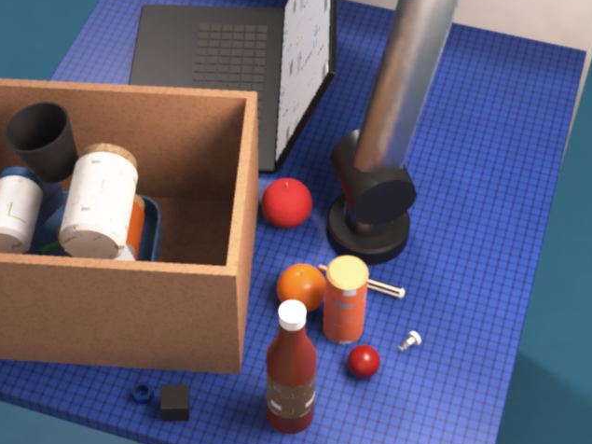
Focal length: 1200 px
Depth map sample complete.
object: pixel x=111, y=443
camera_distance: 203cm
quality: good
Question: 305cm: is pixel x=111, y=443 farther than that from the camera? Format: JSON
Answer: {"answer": false}

